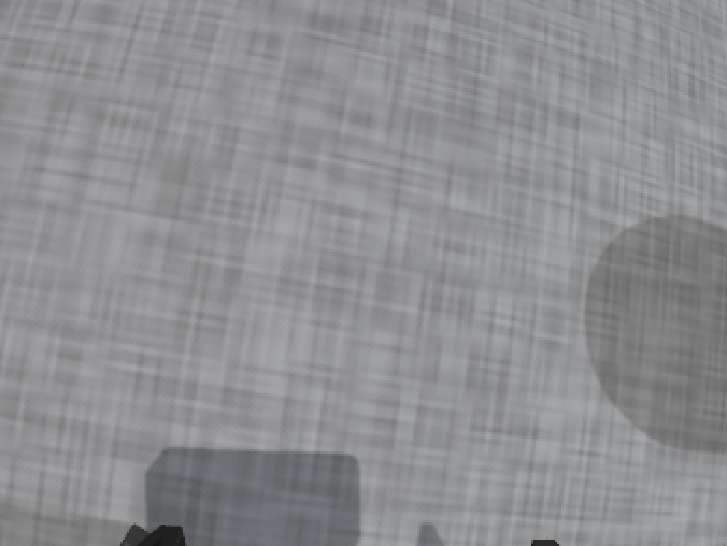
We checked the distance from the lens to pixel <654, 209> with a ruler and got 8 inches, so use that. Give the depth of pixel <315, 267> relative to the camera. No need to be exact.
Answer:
7 inches
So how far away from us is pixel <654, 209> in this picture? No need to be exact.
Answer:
8 inches
